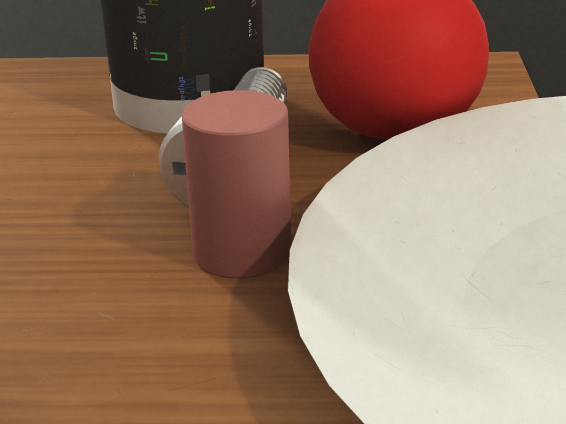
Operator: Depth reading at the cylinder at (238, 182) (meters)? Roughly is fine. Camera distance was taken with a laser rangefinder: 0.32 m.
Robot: According to the information above, 0.32 m.
